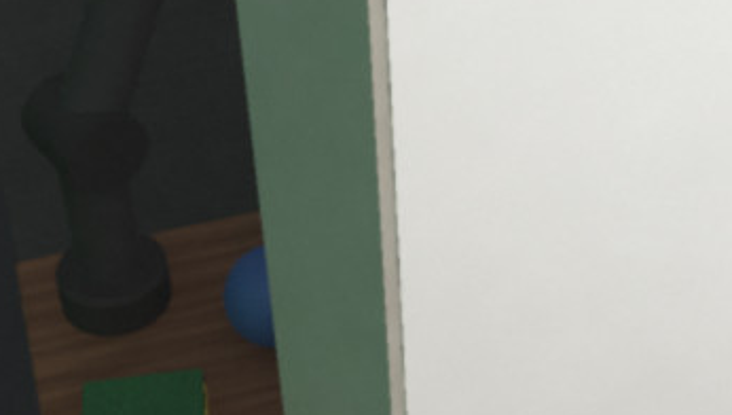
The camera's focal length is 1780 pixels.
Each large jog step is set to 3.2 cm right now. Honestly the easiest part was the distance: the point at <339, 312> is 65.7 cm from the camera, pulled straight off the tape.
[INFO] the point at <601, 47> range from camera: 50.3 cm
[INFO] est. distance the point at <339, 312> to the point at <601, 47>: 19.1 cm
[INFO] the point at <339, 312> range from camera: 65.7 cm
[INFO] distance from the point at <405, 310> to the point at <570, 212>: 5.9 cm
